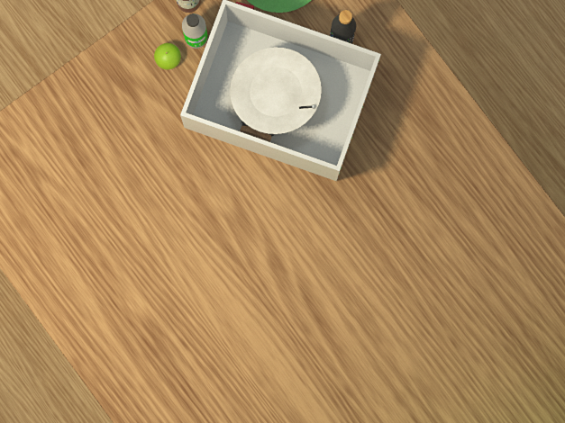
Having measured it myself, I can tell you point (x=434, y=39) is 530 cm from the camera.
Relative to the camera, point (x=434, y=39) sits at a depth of 530 cm.
